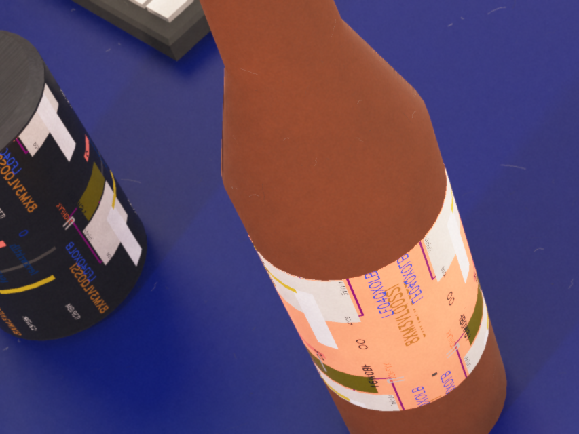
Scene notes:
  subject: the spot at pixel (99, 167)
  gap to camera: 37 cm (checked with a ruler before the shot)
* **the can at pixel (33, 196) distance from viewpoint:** 34.4 cm
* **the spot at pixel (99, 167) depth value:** 37 cm
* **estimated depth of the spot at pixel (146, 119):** 43.6 cm
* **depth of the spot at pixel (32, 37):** 47.9 cm
